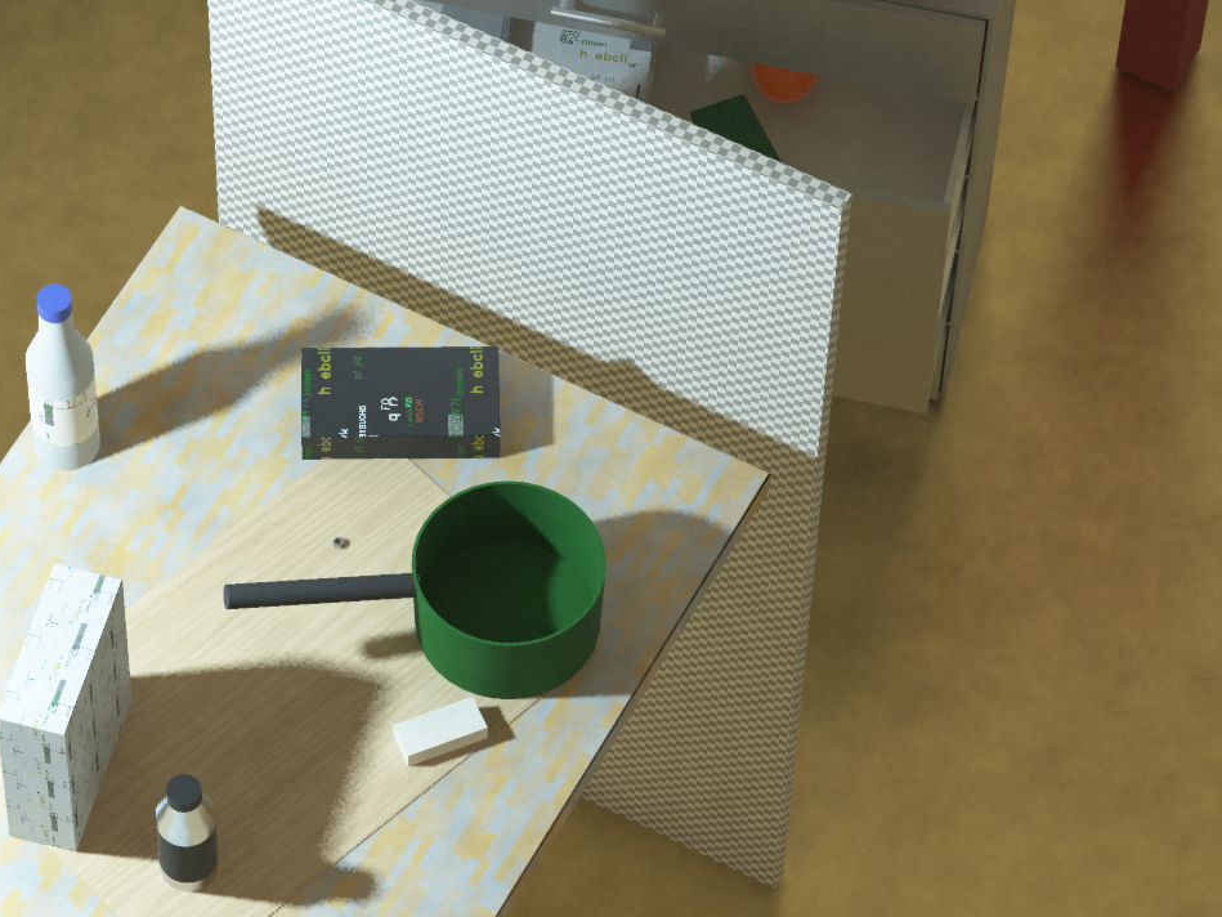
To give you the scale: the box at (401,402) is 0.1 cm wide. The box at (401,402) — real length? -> approx. 0.18 m
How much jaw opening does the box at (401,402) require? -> That 0.1 cm doesn't fit this picture. I'd estimate 0.1 m.
